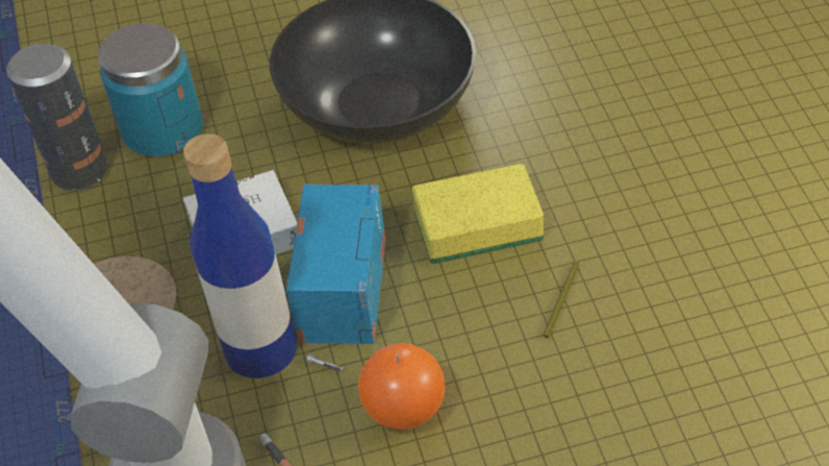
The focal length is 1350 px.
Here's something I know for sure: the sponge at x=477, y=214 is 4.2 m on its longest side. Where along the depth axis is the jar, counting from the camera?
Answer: 46.9 inches.
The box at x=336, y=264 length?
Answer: 5.2 inches.
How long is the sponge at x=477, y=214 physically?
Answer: I think there's been a mix-up: it looks like 4.2 inches, not 4.2 m.
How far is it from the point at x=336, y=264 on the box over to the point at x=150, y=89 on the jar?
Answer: 10.4 inches.
